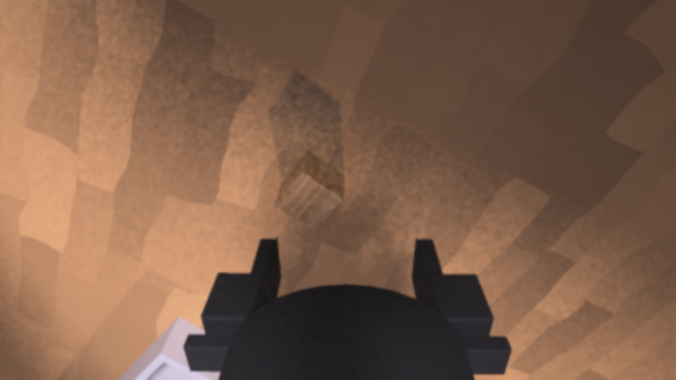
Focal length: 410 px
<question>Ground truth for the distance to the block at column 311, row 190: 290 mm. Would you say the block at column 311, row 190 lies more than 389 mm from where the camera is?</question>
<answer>no</answer>
